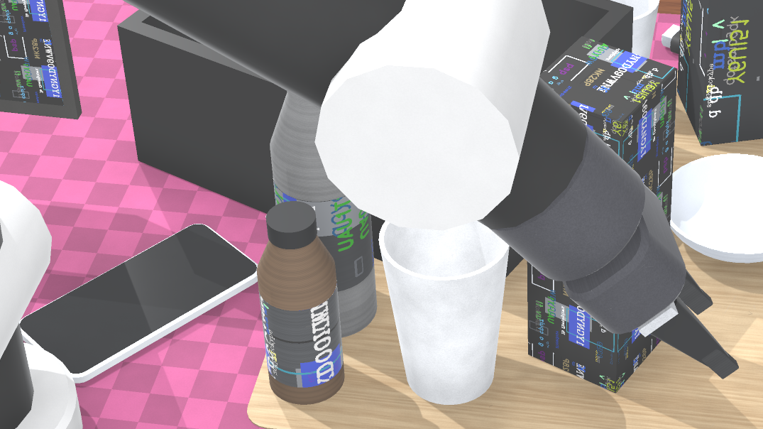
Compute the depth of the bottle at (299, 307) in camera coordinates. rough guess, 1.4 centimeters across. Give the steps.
Physical span ≈ 4.7 cm
Edges: (260, 306), (337, 299)
Apparent span = √((337 - 260)² + (306 - 299)²) = 77 px
Focal length ≈ 1970 px
Depth = focal length × physical span / apparent span = 1970 × 4.7 / 77 = 120.2 cm
